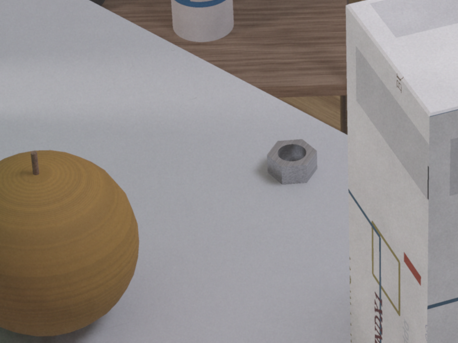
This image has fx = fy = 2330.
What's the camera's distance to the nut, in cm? Approx. 102.7 centimetres
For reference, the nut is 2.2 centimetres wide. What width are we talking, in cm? 2.2 centimetres
